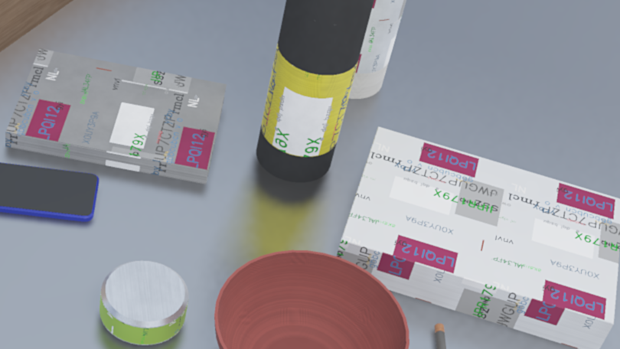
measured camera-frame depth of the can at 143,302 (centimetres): 113.4
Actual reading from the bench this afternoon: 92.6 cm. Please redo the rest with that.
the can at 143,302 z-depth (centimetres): 92.6
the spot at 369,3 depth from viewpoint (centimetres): 98.8
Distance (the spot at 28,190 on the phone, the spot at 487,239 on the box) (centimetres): 39.7
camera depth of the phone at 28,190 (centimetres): 102.1
